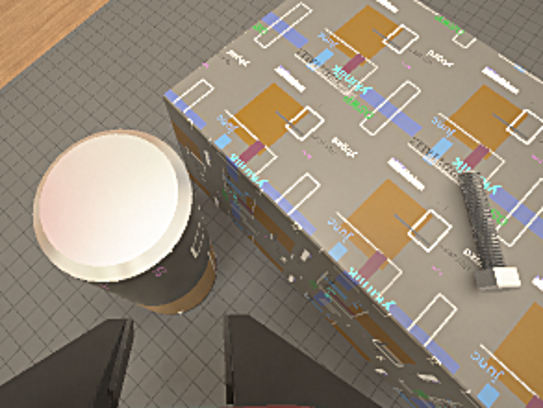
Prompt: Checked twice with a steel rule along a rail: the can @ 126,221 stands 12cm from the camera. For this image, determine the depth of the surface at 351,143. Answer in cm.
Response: 16.8

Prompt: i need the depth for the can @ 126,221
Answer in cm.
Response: 12

